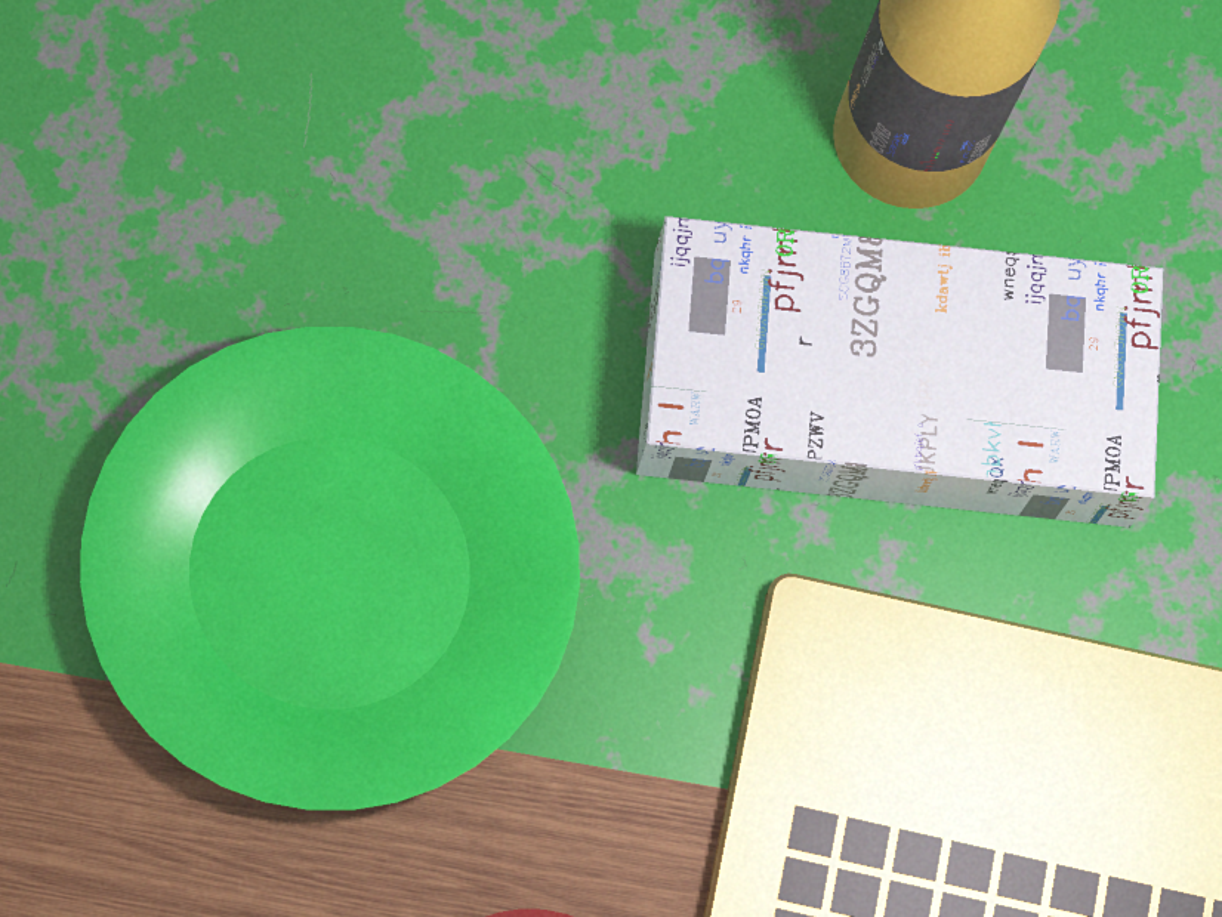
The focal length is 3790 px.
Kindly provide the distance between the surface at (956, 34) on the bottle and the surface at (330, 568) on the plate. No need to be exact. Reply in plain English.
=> ~0.3 m
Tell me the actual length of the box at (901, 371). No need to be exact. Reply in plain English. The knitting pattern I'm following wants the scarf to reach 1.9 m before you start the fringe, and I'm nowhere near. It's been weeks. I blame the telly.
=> close to 0.2 m
